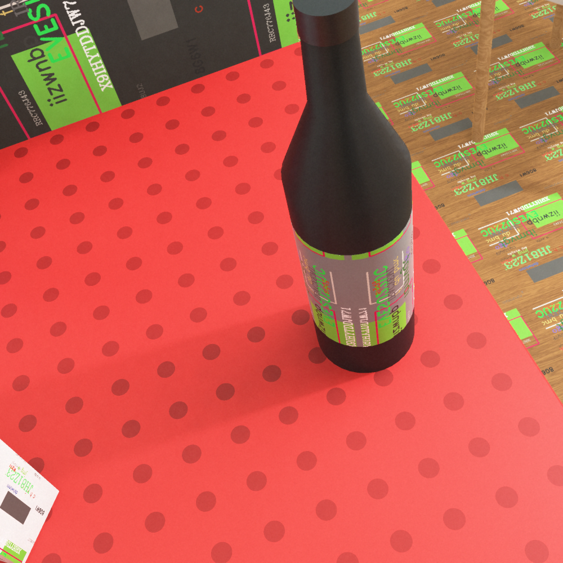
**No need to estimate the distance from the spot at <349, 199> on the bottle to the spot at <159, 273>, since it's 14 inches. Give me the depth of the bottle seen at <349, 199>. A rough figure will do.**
about 21 inches

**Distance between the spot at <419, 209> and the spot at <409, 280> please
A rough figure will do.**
about 8 inches

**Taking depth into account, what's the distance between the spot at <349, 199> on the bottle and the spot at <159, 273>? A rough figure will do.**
14 inches

